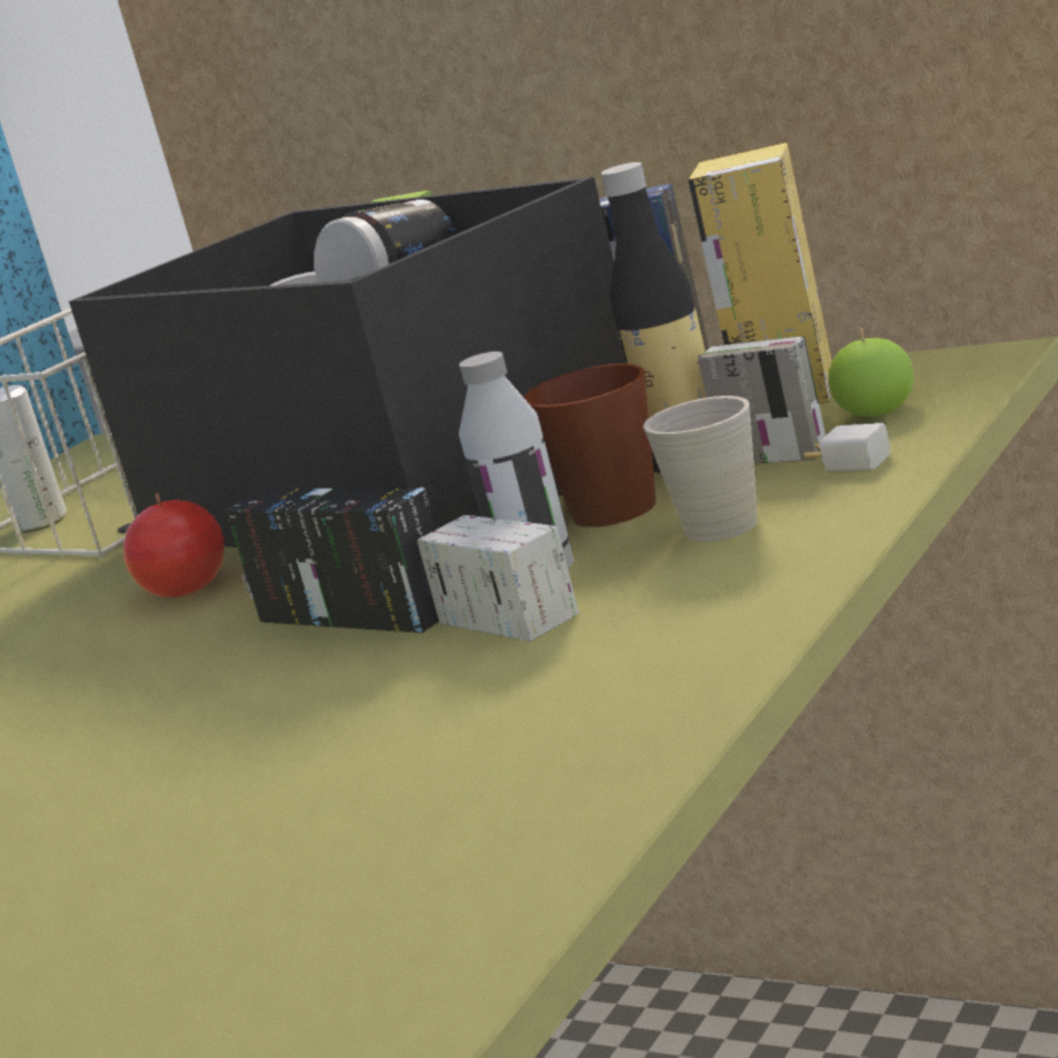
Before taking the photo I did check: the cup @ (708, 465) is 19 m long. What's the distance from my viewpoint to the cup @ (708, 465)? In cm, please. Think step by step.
19 m can't be right, so I'll go by the picture.
Physical span: about 10.2 cm
Edges: (692, 400), (727, 537)
Span in the image = sqrt((727 - 692)^2 + (537 - 400)^2) = 141 px
Focal length: about 1900 px
Distance from the camera = focal length * physical span / span in the image = 1900 * 10.2 / 141 = 137.4 cm
